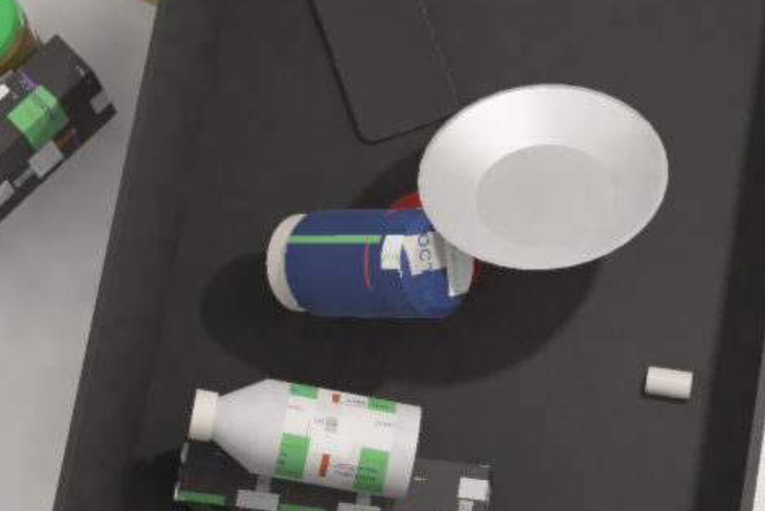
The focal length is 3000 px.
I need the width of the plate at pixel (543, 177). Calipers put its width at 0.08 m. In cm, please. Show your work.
True size: about 8.0 cm (as stated)
Answer: 8.0 cm
